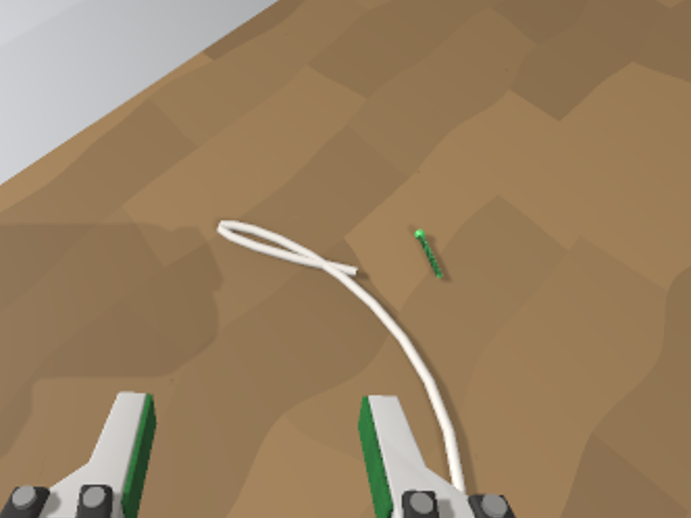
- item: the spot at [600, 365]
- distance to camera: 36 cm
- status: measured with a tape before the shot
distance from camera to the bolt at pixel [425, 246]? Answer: About 37.2 cm
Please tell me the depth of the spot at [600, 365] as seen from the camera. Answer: 36 cm
